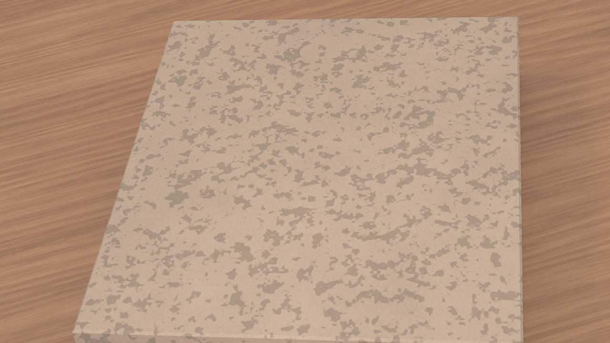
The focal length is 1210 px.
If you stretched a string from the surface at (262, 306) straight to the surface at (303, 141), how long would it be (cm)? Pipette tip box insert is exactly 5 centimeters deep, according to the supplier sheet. About 7.8 centimeters.
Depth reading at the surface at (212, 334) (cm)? About 37.7 centimeters.
